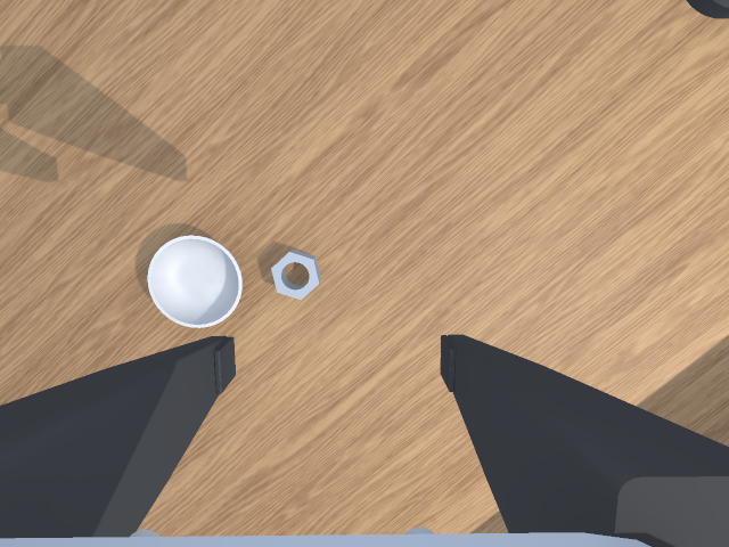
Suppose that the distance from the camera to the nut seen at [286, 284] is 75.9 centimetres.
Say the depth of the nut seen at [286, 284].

75.9 centimetres

